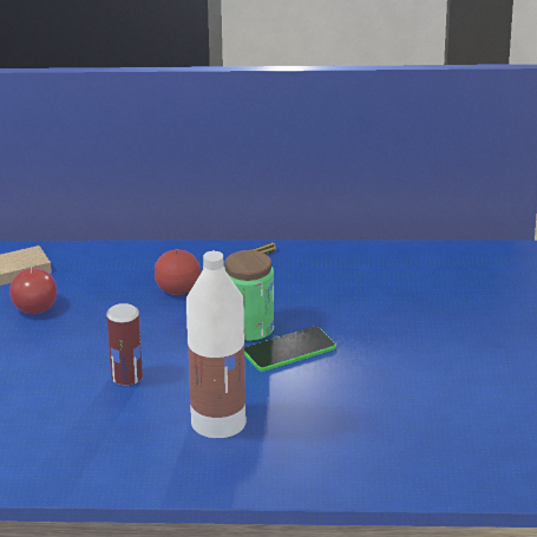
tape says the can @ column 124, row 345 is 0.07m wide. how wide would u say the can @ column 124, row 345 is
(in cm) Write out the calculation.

Real size ≈ 7.0 cm (your figure)
No estimate is needed, so the answer is 7.0 cm.
